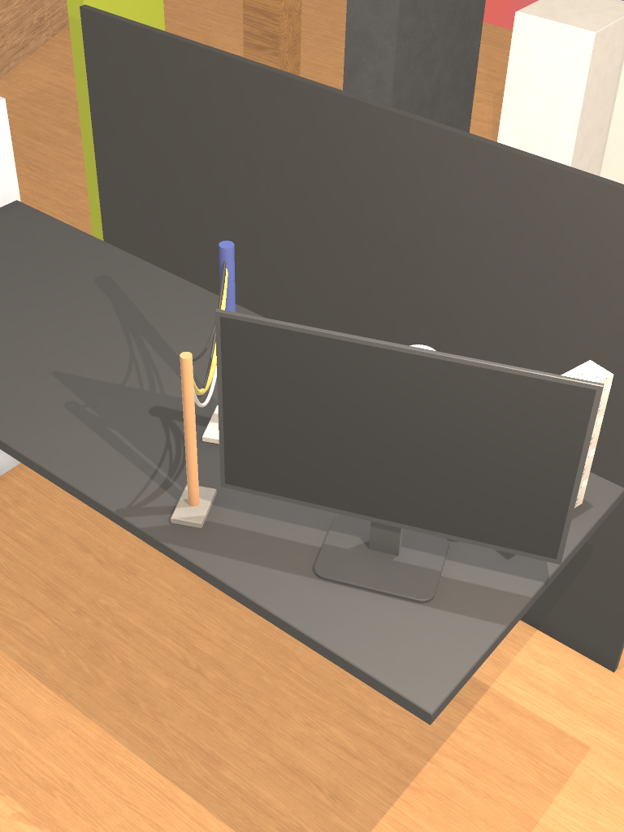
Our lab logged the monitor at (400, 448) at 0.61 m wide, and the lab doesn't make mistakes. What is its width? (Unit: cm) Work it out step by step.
True size = 61.0 cm (given)
Answer: 61.0 cm
